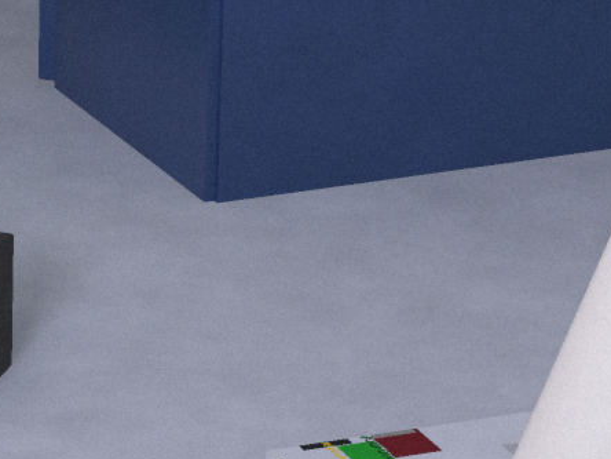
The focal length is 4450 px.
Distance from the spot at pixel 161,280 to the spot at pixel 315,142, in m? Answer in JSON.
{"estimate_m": 0.15}
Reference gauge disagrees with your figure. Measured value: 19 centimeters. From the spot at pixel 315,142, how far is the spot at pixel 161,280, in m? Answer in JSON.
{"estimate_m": 0.19}
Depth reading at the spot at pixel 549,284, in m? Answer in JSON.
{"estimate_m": 2.65}
